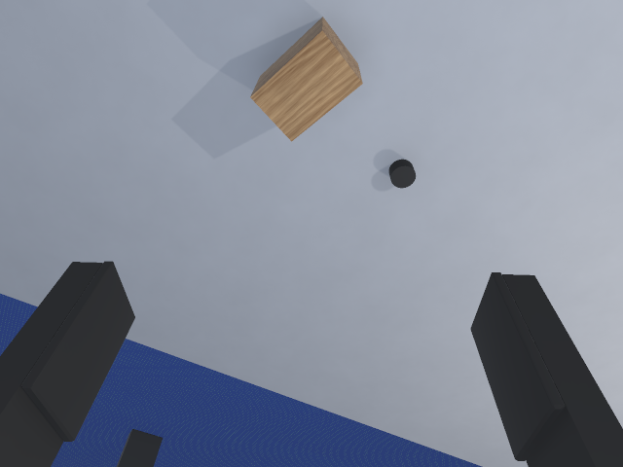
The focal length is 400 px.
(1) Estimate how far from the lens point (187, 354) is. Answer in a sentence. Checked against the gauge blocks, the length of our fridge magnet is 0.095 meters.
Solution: The camera is 0.715 meters from point (187, 354).
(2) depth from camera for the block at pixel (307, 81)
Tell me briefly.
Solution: Roughly 0.36 meters.
